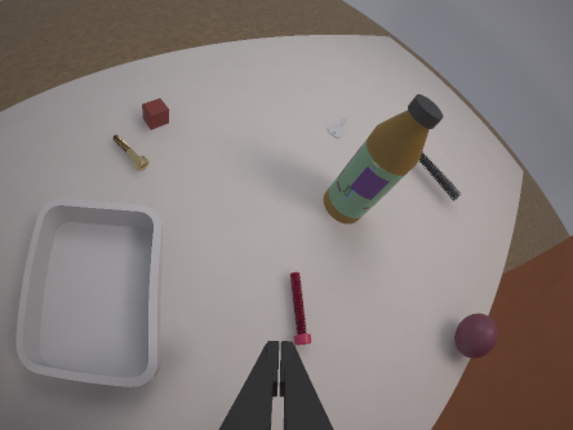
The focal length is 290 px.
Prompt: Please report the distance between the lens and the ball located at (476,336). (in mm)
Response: 258

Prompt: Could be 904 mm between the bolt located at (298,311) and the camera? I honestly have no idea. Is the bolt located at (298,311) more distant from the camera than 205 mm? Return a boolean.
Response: True

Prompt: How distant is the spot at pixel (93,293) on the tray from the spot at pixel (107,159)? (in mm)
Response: 146

